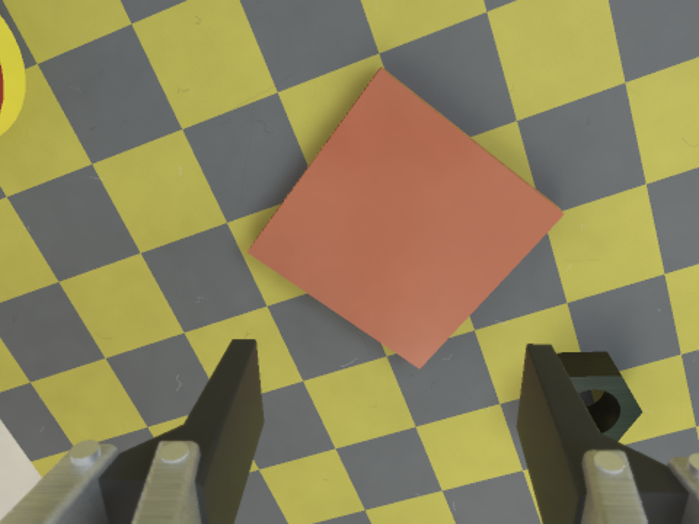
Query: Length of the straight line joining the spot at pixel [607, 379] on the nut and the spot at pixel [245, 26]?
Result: Just about 20.8 cm.
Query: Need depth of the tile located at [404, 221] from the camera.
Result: The tile located at [404, 221] sits about 25.1 cm away.
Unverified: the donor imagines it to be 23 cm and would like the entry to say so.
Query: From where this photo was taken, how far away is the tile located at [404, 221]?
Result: Estimated at 25.1 cm.
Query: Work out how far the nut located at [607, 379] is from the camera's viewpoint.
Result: 26.1 cm or so.
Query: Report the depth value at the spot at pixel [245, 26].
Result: The camera is 23.6 cm from the spot at pixel [245, 26].
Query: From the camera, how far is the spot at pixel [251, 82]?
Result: 24.4 cm or so.
